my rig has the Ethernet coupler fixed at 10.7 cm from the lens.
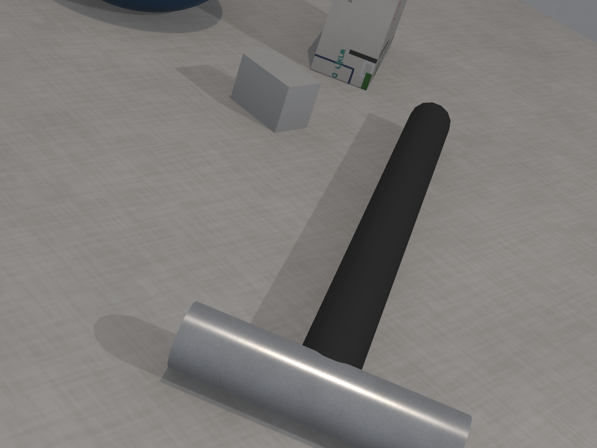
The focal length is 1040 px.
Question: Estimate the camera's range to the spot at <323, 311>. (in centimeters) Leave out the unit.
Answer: 41.7

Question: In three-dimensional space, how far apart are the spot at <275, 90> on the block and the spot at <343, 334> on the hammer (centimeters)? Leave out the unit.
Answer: 21.6

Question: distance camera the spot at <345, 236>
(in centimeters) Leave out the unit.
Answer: 51.3

